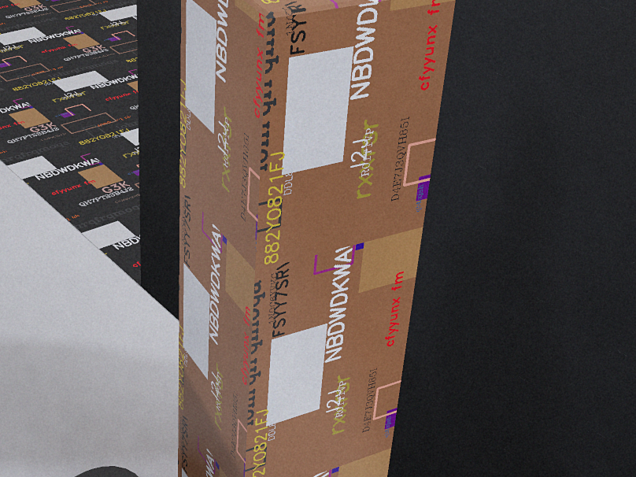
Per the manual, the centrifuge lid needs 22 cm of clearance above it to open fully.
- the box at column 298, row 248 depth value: 27 cm.
